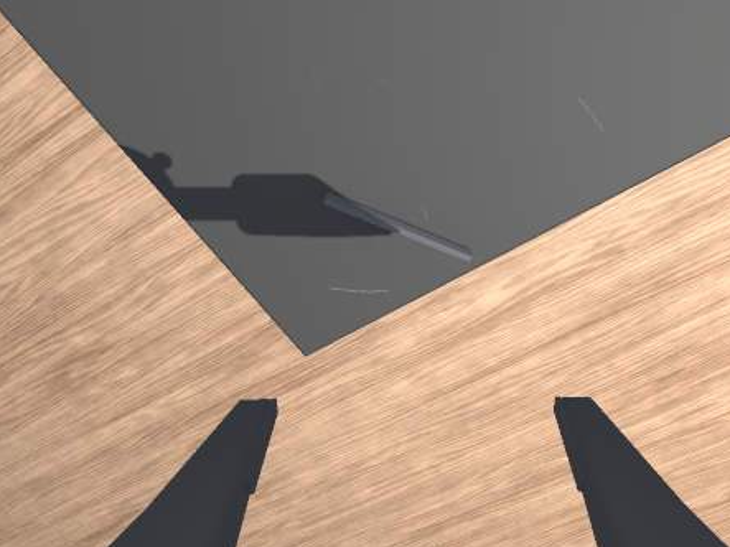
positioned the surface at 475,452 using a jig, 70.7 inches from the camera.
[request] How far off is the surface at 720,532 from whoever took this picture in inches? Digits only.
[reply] 75.1
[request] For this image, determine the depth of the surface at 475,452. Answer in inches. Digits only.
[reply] 70.7
